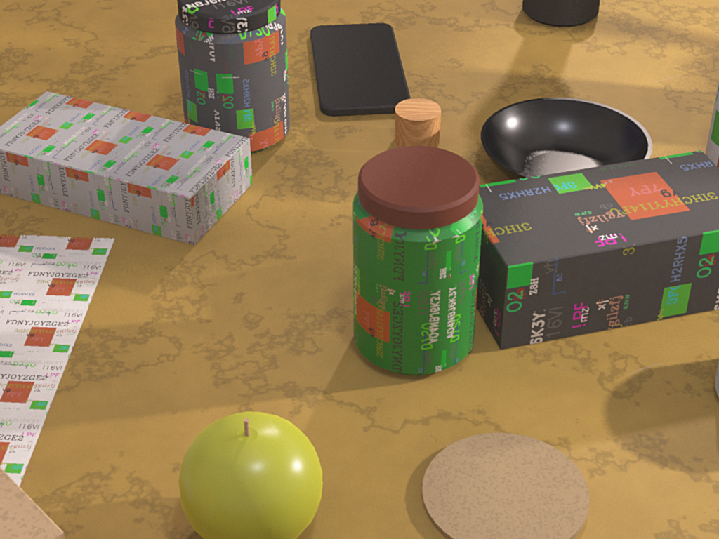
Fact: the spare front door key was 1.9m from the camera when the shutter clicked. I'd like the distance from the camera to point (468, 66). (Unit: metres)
1.104m
